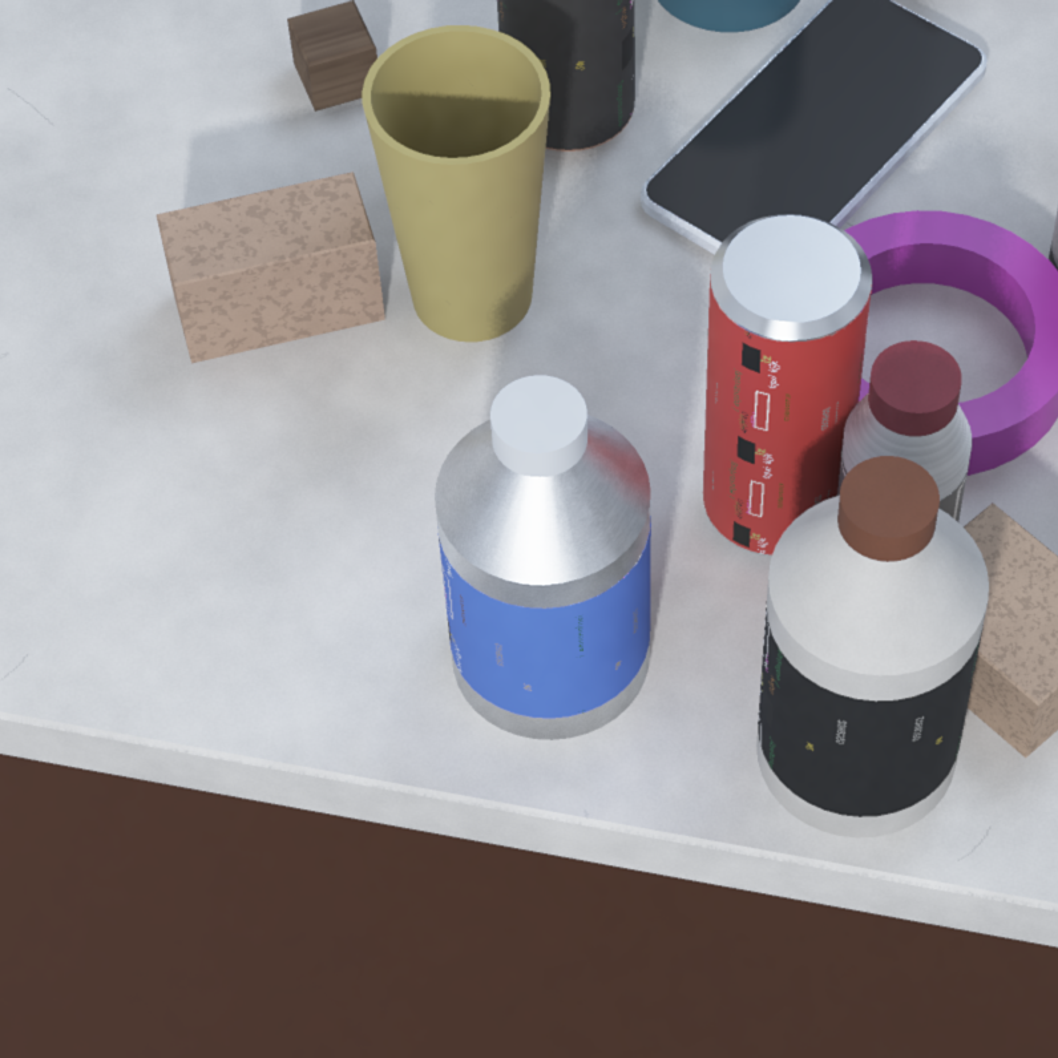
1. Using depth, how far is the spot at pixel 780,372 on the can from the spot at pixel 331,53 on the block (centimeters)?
~29.1 centimeters
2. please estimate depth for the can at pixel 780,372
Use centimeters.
~91.3 centimeters
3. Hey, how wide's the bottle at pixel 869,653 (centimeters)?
~6.7 centimeters
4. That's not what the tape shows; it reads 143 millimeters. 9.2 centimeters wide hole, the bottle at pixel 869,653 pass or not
No
